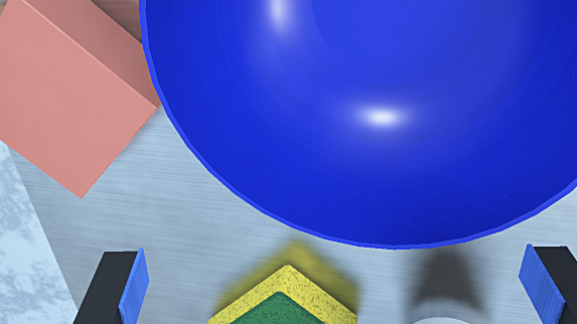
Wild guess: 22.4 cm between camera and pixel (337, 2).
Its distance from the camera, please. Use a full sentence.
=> Pixel (337, 2) sits 27.9 cm from the camera.
